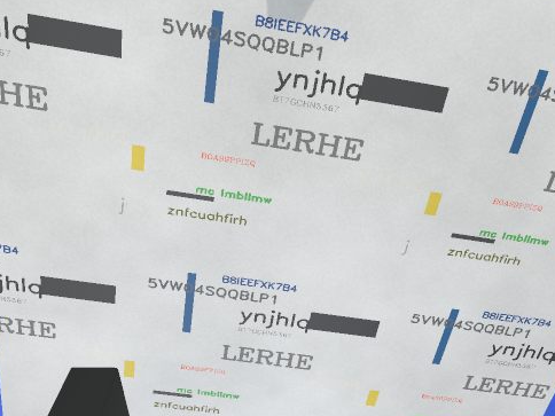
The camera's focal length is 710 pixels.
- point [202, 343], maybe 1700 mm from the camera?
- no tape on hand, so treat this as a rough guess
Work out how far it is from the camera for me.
I'd say 264 mm.
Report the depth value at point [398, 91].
Depth: 202 mm.
